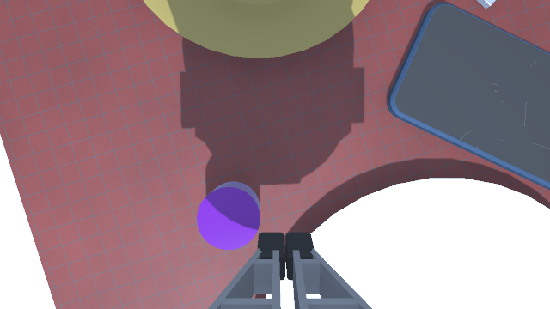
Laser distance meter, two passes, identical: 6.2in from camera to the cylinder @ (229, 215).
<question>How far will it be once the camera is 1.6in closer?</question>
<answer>Going by the figure you gave, it's 4.6in.</answer>
